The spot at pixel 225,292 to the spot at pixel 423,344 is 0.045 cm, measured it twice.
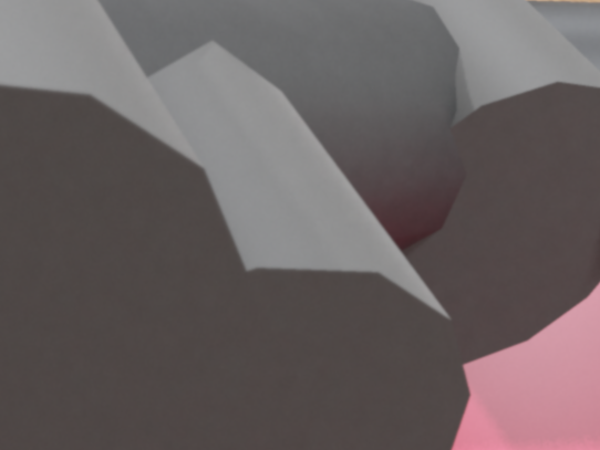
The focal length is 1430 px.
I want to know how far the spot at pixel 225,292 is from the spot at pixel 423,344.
About 0.045 metres, going by the photo. Is 0.045 cm a typo?
